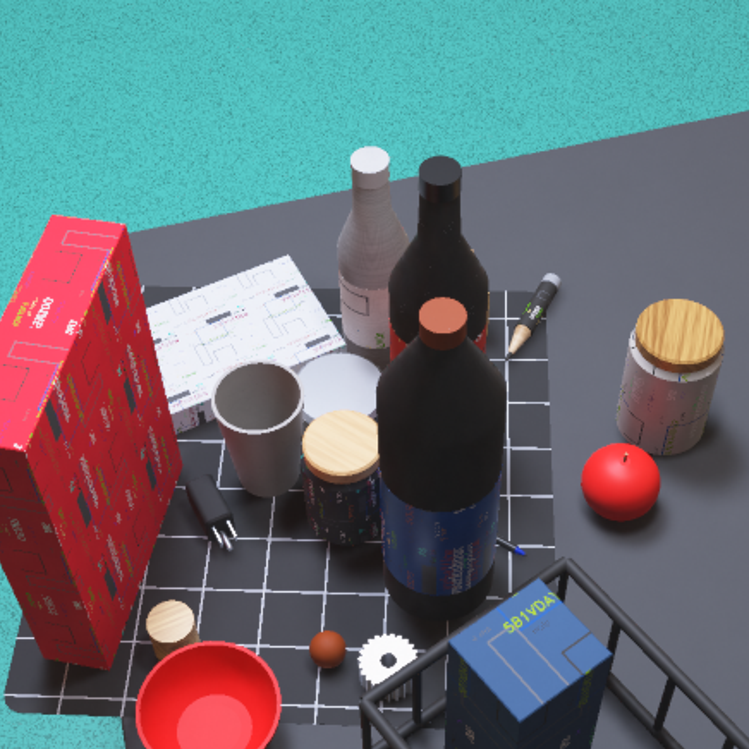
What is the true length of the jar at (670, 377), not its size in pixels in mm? 134 mm.
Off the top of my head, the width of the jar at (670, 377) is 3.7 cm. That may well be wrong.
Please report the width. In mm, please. 70 mm.
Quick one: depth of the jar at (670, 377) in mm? 1086 mm.
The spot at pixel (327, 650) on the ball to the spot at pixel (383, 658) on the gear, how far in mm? 44 mm.
